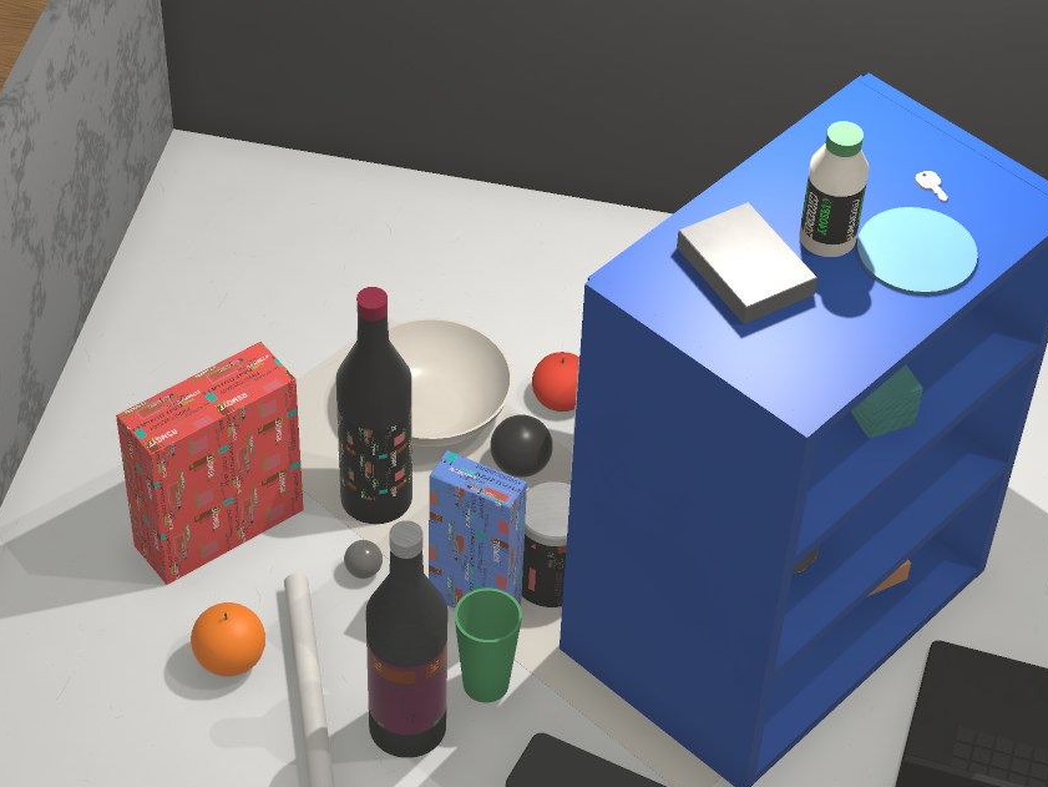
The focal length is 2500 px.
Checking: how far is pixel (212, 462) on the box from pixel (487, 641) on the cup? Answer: They're about 0.33 m apart.
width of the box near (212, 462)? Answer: About 0.19 m.
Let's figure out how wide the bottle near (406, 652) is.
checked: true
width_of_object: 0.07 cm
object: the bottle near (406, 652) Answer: Roughly 0.07 m. The 0.07 cm figure must have the wrong number or unit.
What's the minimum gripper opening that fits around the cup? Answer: Something like 0.06 m.
